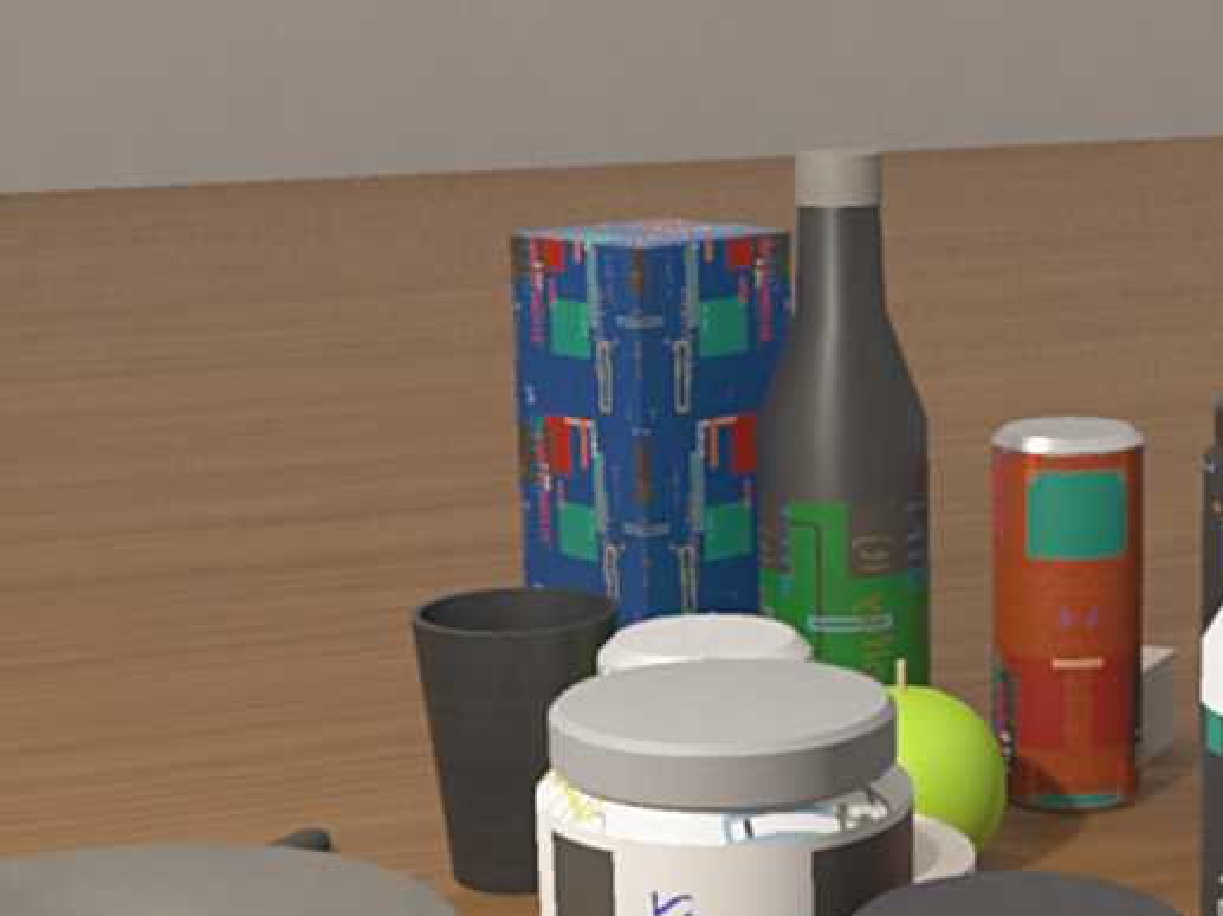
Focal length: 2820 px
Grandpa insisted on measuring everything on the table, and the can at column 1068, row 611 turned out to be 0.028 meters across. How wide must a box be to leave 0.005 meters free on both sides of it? That would be 0.038 meters.
